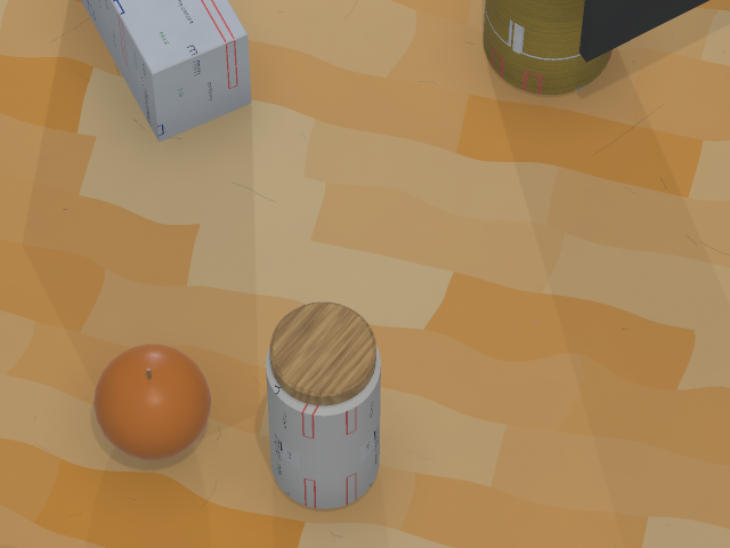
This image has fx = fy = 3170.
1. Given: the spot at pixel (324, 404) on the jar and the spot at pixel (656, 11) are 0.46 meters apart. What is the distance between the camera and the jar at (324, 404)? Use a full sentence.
Relative to the camera, the jar at (324, 404) sits at a depth of 2.33 meters.
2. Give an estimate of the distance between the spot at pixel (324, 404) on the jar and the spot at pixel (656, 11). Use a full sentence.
Going straight from the spot at pixel (324, 404) on the jar to the spot at pixel (656, 11) covers 0.46 meters.
